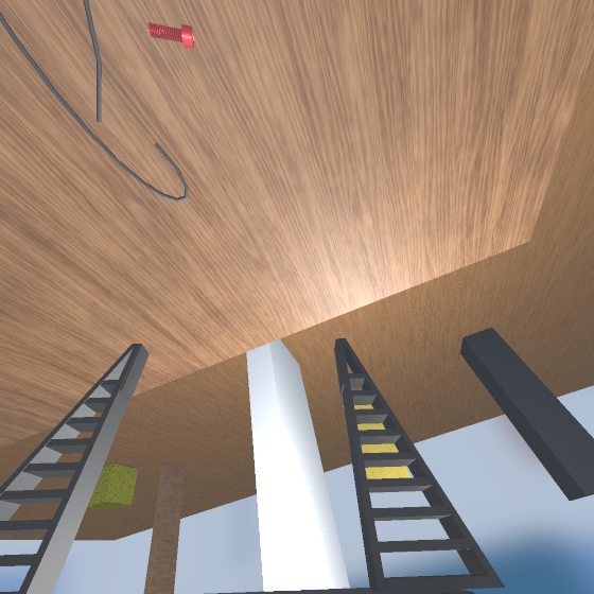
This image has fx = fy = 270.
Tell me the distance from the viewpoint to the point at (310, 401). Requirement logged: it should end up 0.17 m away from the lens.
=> 2.236 m
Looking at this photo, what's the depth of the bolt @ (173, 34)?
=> 0.194 m
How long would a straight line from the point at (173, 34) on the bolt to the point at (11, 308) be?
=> 0.354 m
